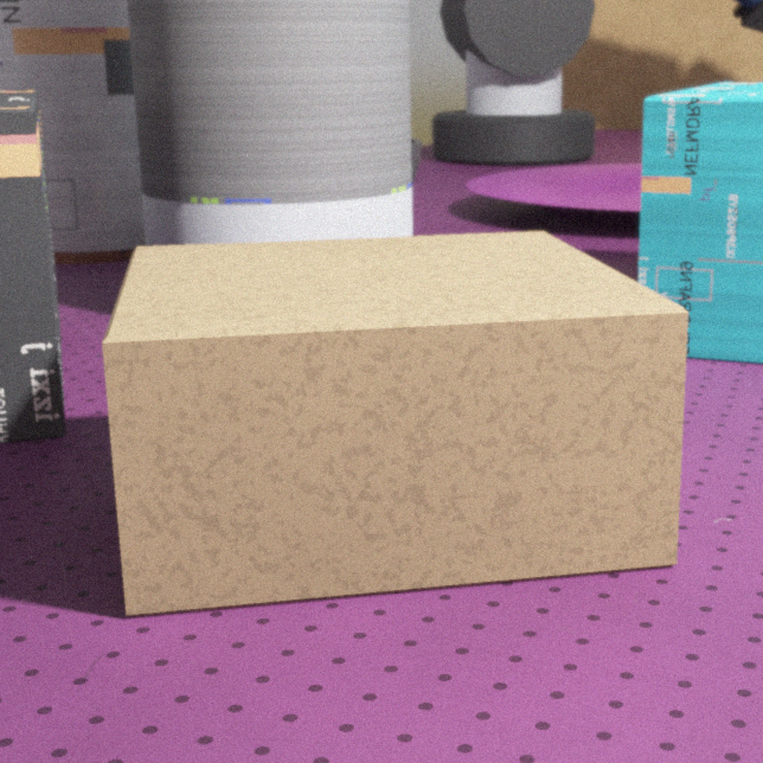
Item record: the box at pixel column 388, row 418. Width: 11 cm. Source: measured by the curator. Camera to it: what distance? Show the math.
Actual size ~ 11.0 cm (as stated)
Edges: (110, 434), (683, 383)
Apparent size = sqrt((683 - 110)**2 + (434 - 383)**2) = 575 px
Focal length ~ 1210 px
Depth = focal length * actual size / apparent size = 1210 * 11.0 / 575 = 23.1 cm
